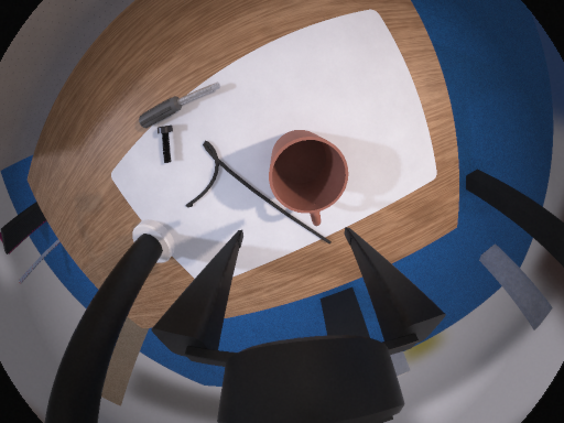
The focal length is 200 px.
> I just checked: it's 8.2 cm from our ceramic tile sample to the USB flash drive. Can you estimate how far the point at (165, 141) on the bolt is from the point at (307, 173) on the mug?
20.8 cm.
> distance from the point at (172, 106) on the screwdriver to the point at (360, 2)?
30.8 cm.
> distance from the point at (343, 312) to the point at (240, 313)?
133.2 cm.
